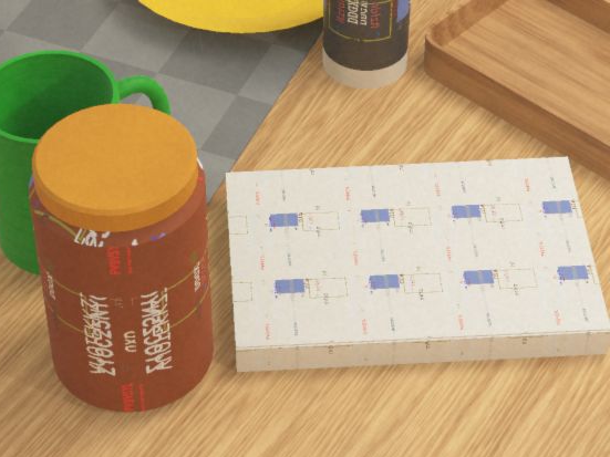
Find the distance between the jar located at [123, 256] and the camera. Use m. Around 0.885 m
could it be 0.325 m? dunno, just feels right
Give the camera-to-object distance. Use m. Around 0.885 m
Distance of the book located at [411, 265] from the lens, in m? Around 1.025 m
